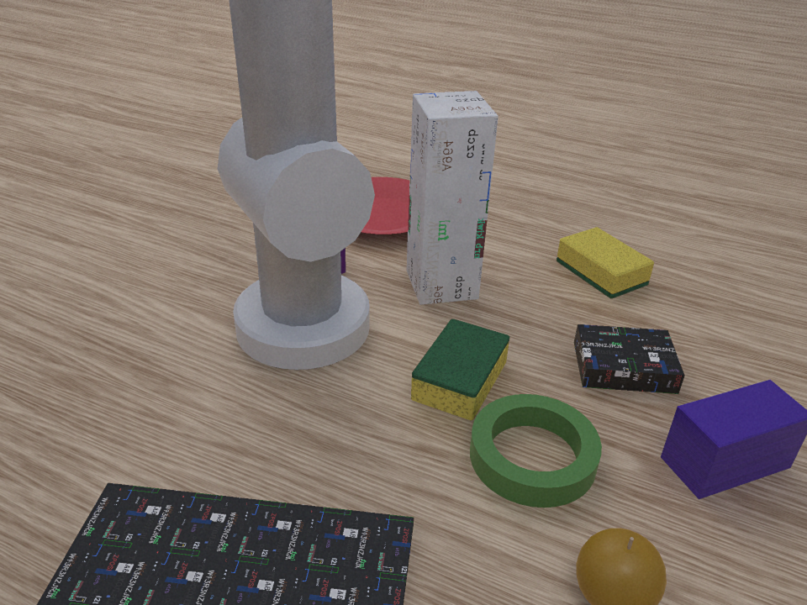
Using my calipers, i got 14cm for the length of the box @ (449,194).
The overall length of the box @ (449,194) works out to 14cm.
